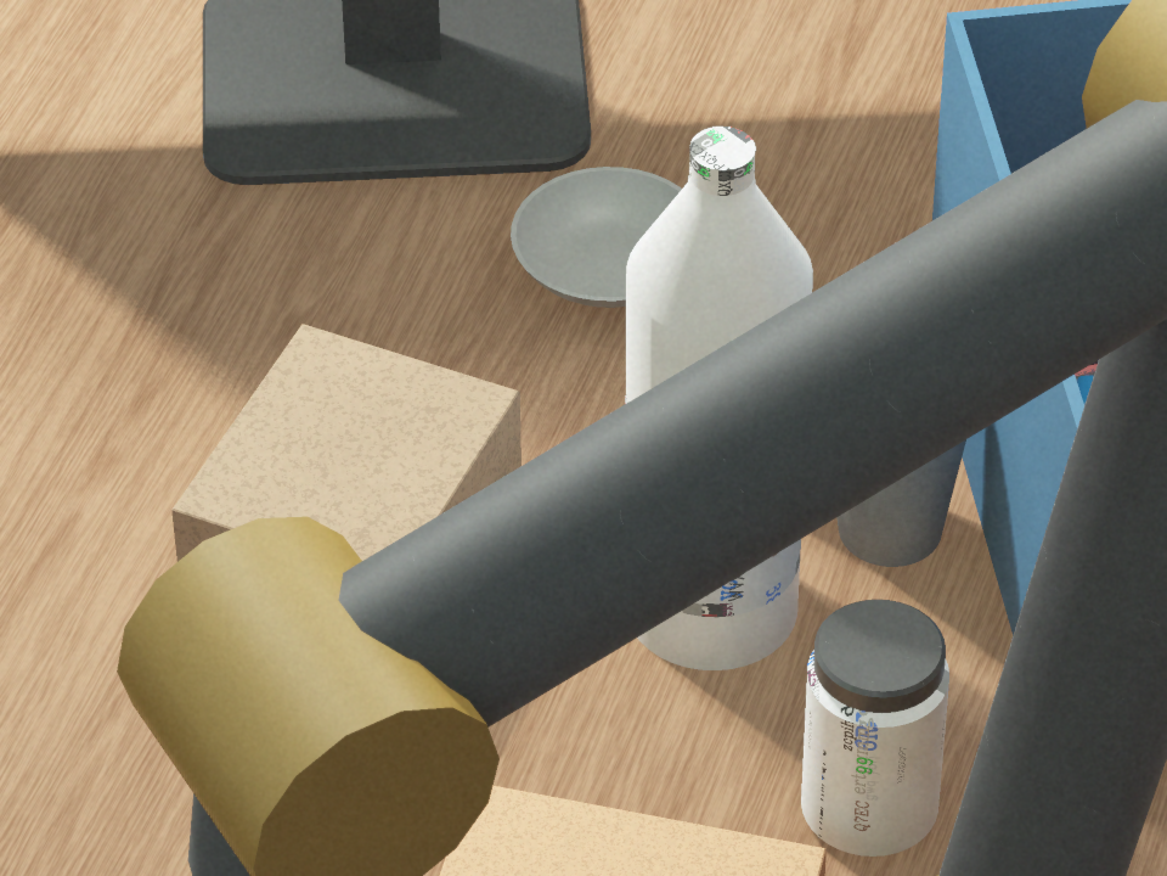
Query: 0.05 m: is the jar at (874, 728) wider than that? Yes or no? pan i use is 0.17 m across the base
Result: Yes.
